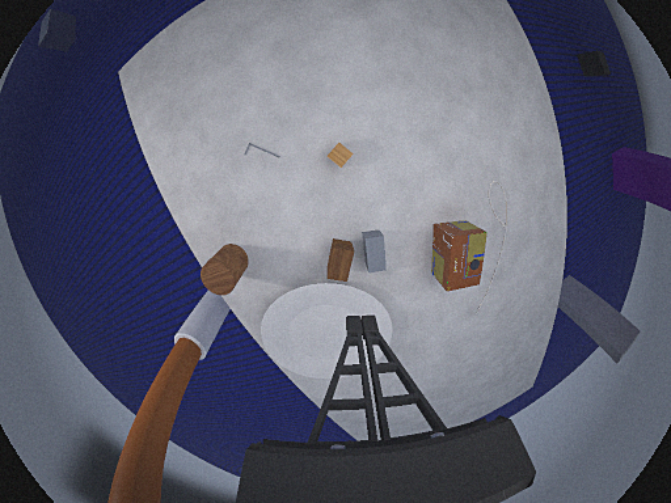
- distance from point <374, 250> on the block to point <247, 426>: 2792 mm.
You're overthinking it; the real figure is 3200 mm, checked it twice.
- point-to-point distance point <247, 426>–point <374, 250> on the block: 3200 mm.
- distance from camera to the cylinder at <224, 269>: 364 mm.
